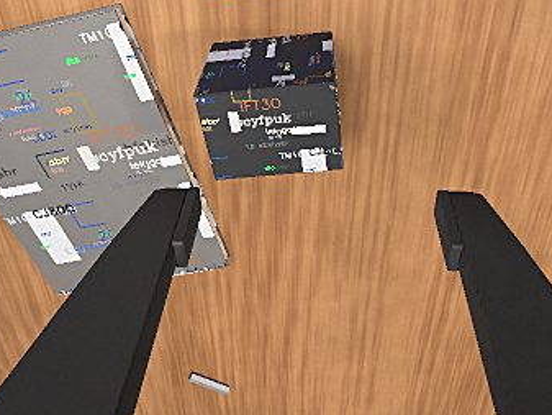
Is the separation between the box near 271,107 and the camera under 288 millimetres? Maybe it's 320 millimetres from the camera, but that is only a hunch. Yes.
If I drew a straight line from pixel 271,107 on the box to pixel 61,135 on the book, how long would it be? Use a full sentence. A straight line from pixel 271,107 on the box to pixel 61,135 on the book would be 135 millimetres long.
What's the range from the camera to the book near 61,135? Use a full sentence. The depth of the book near 61,135 is 320 millimetres.
